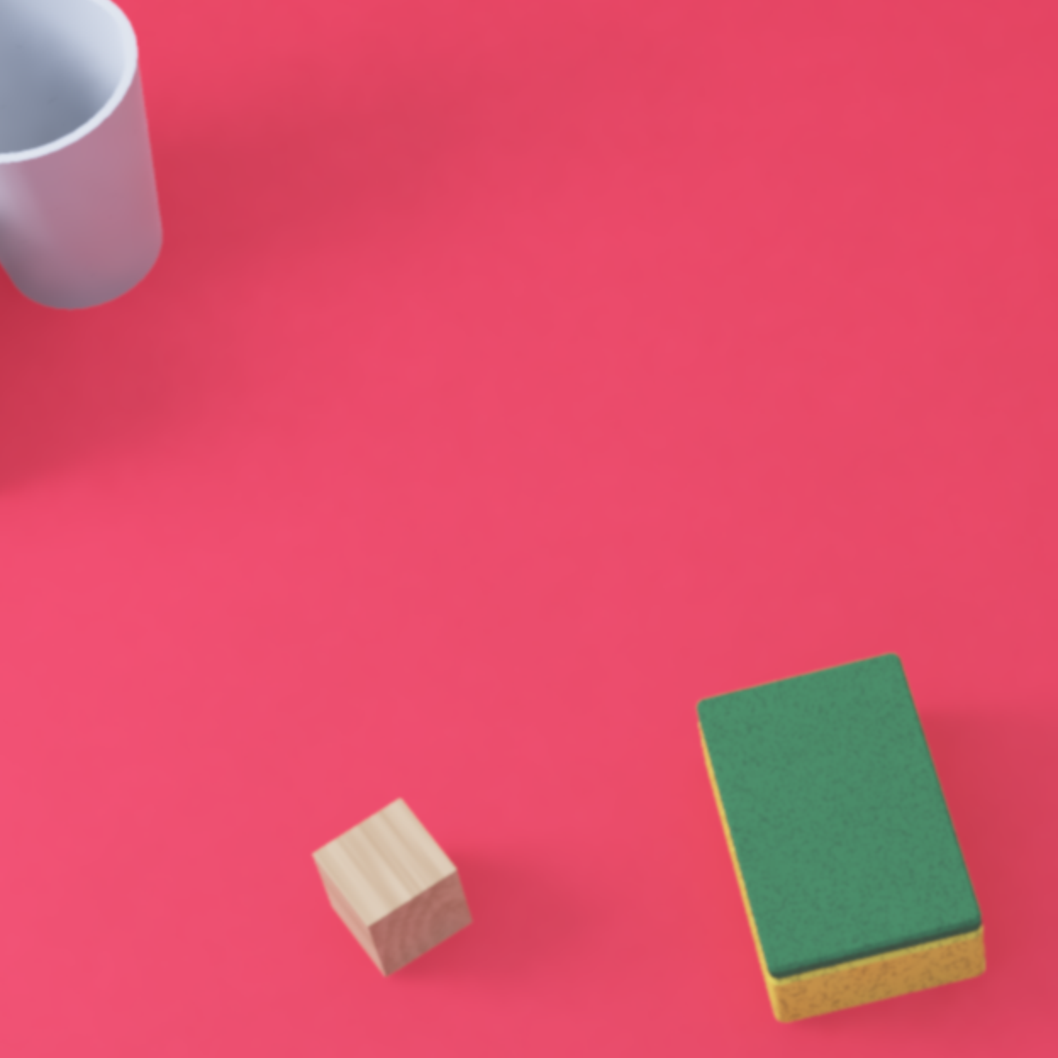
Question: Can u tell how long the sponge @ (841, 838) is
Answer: Roughly 9.1 cm.

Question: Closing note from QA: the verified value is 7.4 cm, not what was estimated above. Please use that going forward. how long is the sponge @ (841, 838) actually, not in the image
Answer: 7.4 cm.

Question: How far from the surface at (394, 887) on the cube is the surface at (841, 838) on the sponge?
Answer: Roughly 9.7 cm.

